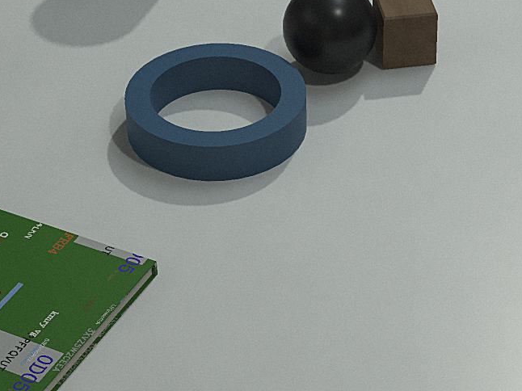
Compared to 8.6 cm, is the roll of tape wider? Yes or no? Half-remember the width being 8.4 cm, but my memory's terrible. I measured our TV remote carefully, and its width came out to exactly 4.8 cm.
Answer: Yes.
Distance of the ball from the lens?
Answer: Around 106.2 cm.
